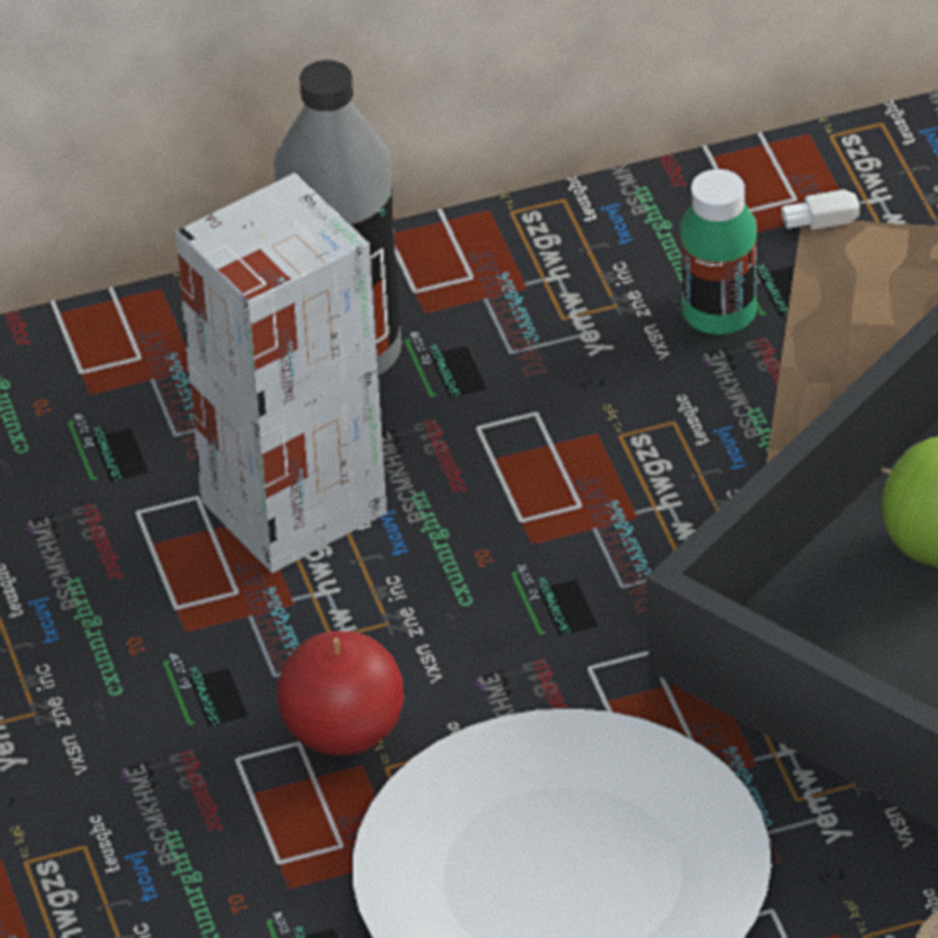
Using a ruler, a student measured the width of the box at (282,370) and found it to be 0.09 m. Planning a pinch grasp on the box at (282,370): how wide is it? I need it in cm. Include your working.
Physical size ~ 9.0 cm (from the question)
Answer: 9.0 cm
